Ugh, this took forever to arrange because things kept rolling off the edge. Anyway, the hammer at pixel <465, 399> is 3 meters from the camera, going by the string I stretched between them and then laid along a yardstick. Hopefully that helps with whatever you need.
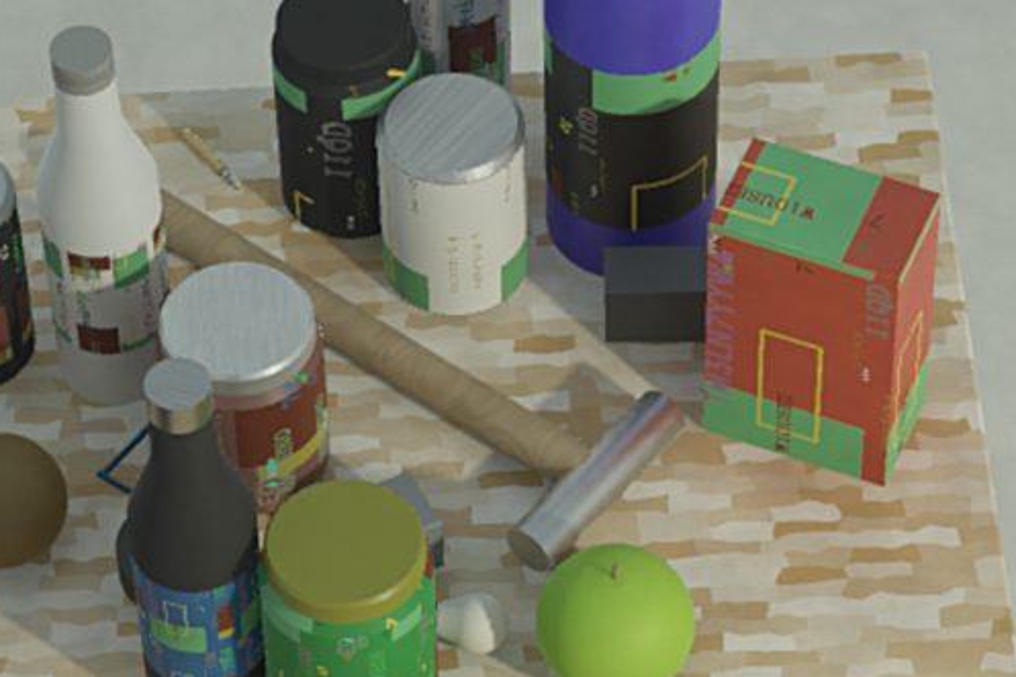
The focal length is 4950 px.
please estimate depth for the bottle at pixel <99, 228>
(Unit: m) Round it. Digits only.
2.9
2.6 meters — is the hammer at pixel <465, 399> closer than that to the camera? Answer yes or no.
no
